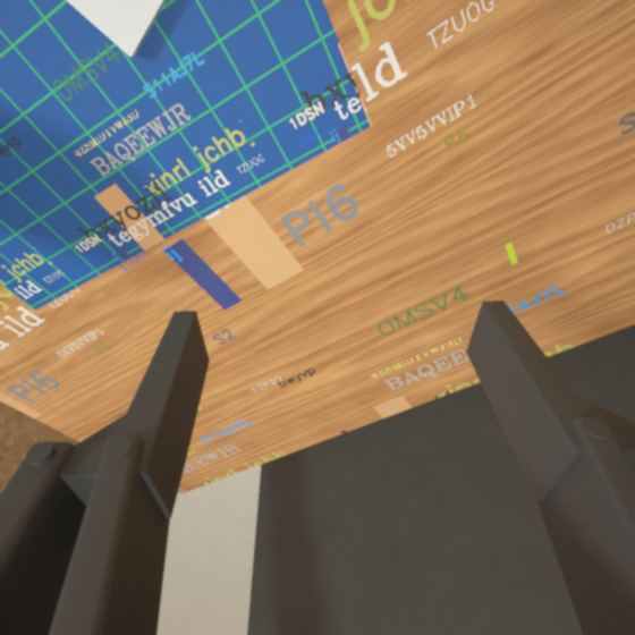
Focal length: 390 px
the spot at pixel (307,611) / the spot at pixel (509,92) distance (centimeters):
52.3
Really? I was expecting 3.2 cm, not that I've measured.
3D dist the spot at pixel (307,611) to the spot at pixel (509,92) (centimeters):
52.3
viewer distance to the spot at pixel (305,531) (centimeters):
50.9
